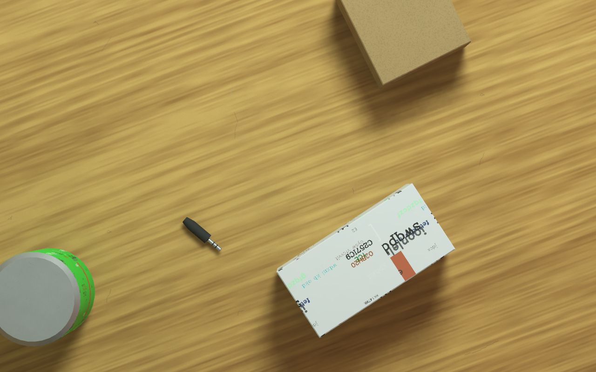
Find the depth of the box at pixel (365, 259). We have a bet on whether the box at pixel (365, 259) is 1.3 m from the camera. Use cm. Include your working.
Actual size ≈ 6.4 cm
Opposite edges: (343, 225), (387, 293)
Size in the image = √((387 − 343)² + (293 − 225)²) = 81 px
Focal length ≈ 1820 px
Depth = focal length × actual size / size in the image = 1820 × 6.4 / 81 = 143.8 cm
